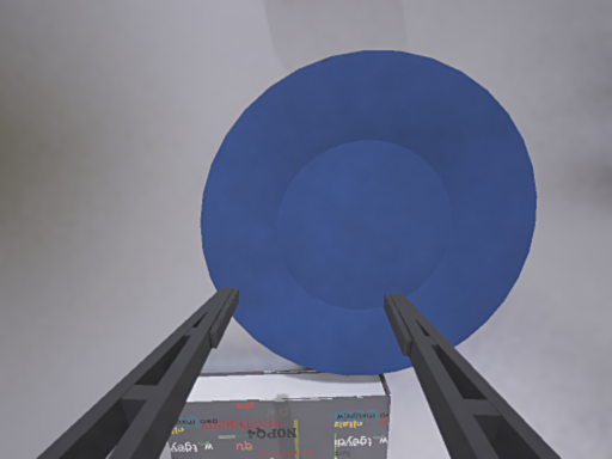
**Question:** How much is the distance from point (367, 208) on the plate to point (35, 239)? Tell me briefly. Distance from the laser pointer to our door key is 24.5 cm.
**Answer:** ~17.4 cm

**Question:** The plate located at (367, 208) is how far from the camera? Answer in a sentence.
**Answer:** That's 14.9 cm.

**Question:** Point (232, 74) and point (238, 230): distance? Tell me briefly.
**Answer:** Somewhere around 7.2 cm.

